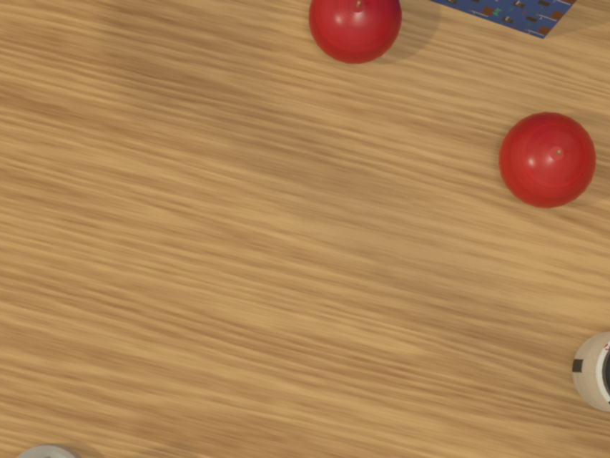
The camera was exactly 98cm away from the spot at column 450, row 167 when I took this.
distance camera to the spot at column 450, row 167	98cm.
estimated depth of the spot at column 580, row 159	92.3cm.
